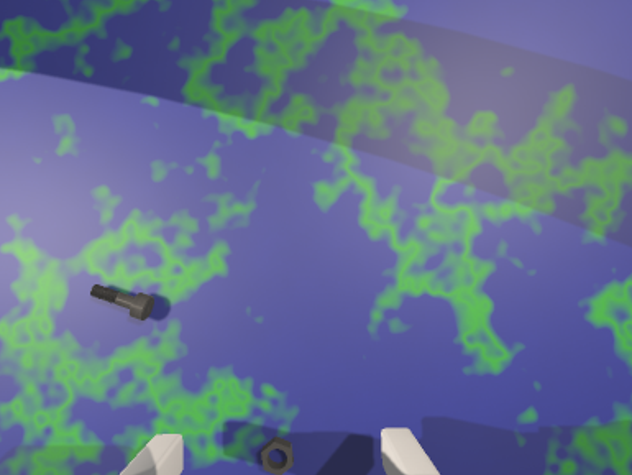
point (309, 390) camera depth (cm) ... 18.4
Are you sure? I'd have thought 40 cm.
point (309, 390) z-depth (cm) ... 18.4
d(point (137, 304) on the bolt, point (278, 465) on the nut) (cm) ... 9.3
